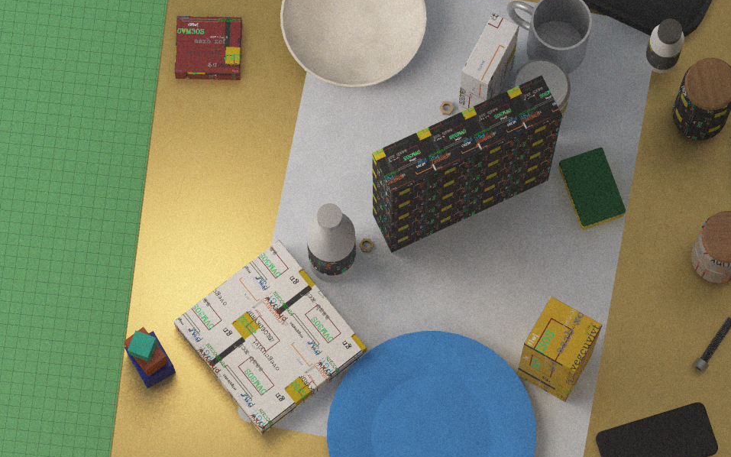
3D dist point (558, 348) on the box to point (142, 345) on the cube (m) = 0.51
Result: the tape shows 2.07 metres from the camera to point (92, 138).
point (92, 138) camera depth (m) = 2.07
